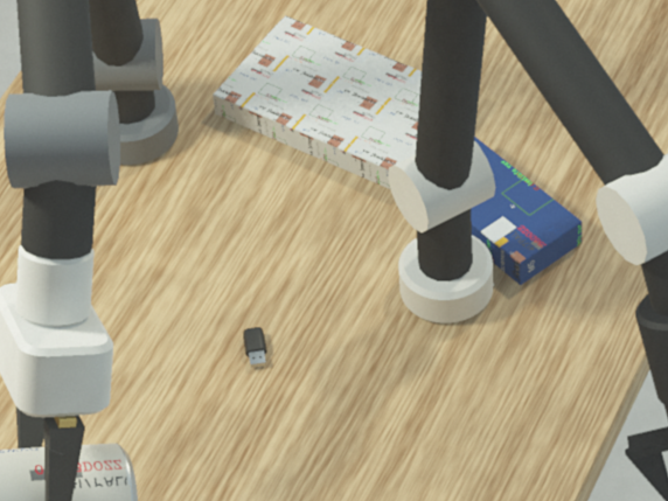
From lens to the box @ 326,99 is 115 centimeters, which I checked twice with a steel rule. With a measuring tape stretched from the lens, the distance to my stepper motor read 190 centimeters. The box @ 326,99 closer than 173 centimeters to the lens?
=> yes
